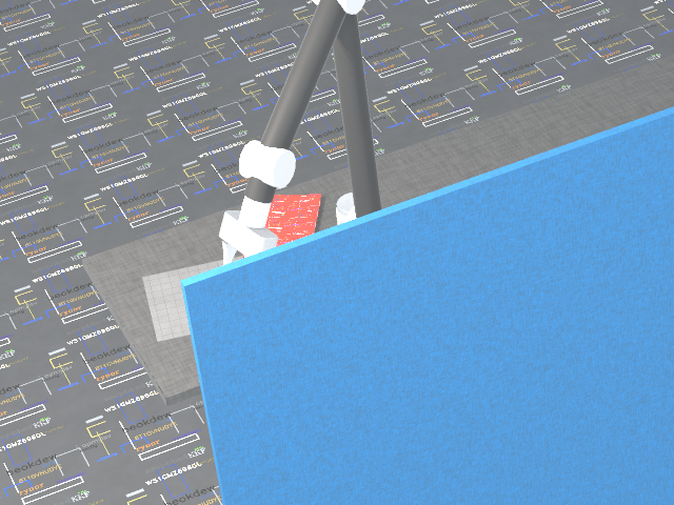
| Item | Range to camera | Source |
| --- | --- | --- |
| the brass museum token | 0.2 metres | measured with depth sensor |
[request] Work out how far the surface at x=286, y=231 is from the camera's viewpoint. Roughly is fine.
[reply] 5 metres
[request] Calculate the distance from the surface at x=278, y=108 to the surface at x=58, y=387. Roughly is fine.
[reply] 1.7 metres
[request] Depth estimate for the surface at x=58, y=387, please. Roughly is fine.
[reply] 5.7 metres
